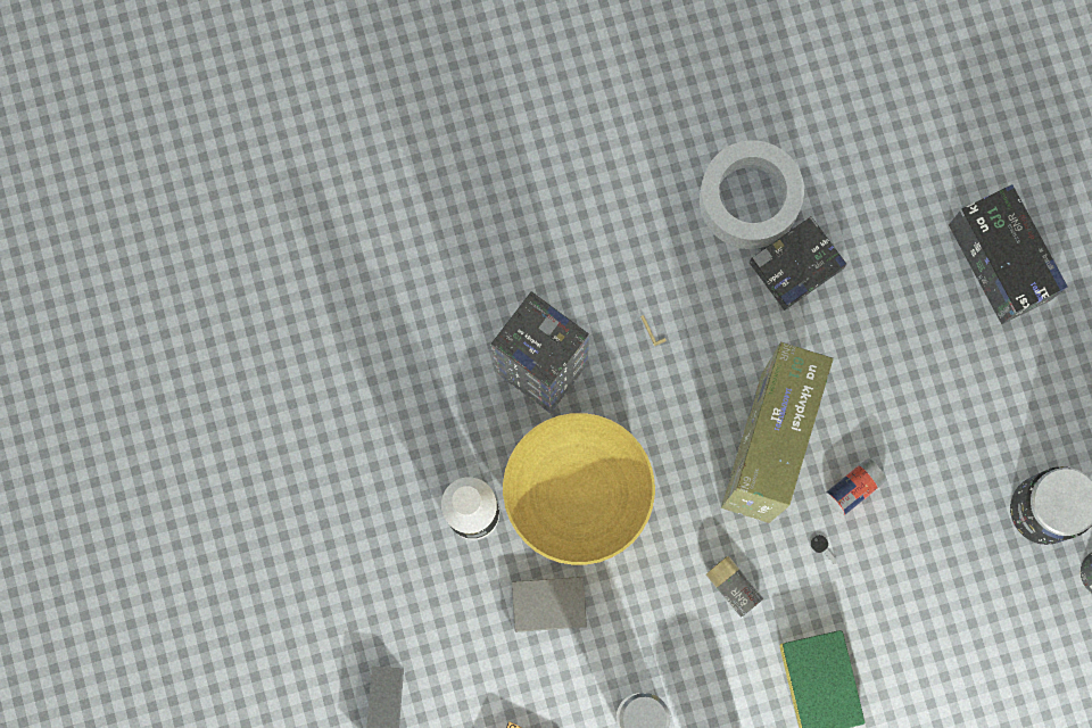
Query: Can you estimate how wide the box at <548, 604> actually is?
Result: Something like 0.05 meters.
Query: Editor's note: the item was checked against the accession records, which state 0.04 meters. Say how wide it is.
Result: From what you told me, 0.04 meters.
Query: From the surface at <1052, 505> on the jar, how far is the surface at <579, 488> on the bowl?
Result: Straight line: 0.38 meters.
